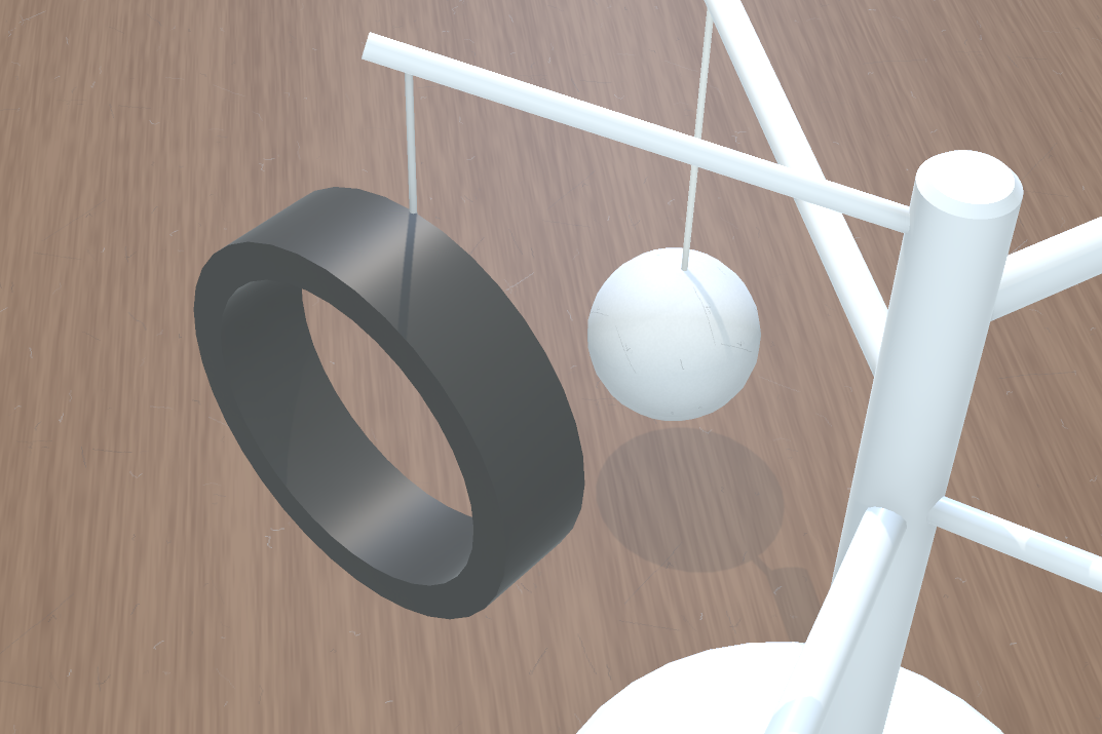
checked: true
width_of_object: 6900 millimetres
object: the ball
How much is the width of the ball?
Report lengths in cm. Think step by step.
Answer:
6900 millimetres can't be right, so I'll go by the picture.
Depth ≈ 58.4 cm
Edge pixels: (587, 334), (760, 334)
Span in the image = 760 - 587 = 173 px
Focal length ≈ 1820 px
Real span = depth × span in the image / focal length = 58.4 × 173 / 1820 = 5.6 cm
